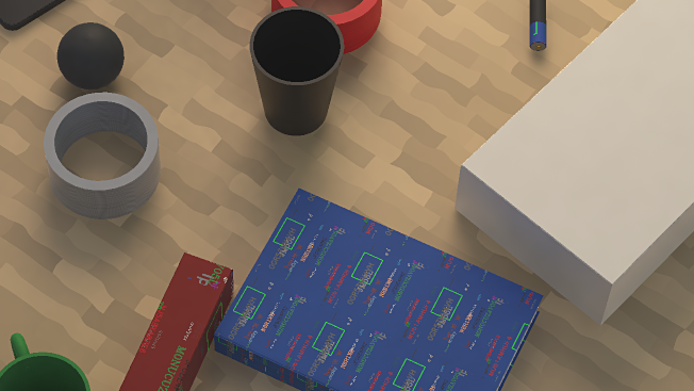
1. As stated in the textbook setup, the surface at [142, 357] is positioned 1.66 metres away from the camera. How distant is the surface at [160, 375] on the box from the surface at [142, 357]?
around 0.02 metres
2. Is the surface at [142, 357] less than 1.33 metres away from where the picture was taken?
no
